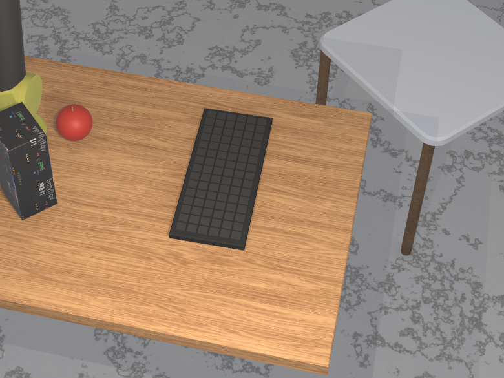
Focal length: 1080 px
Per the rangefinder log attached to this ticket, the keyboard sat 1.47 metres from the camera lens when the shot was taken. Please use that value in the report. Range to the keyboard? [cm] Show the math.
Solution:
Depth = 147.0 cm (from the question)
There's nothing to calculate: the depth is 147.0 cm.
